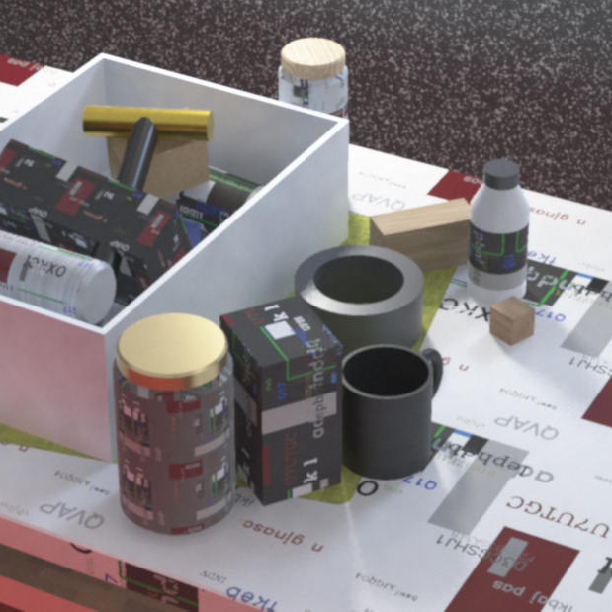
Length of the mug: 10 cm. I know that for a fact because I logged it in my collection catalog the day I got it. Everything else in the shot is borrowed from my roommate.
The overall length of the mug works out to 10 cm.
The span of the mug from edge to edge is 7 cm.
